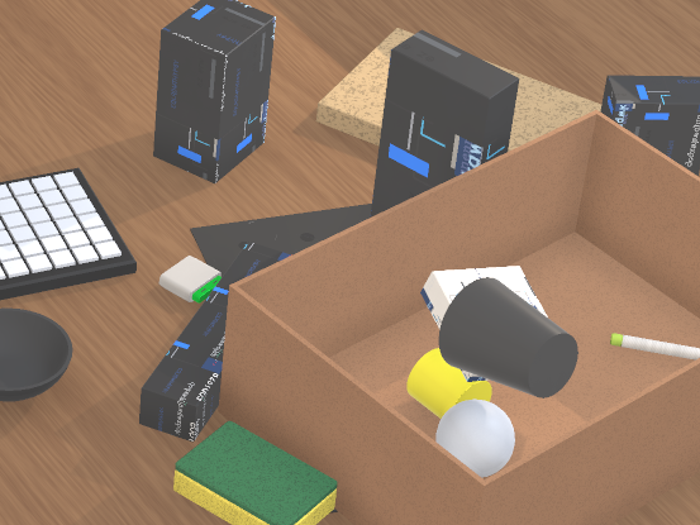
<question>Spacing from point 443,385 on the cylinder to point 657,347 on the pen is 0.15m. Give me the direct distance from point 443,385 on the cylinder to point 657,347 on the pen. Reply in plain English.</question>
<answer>Going straight from point 443,385 on the cylinder to point 657,347 on the pen covers 0.15m.</answer>
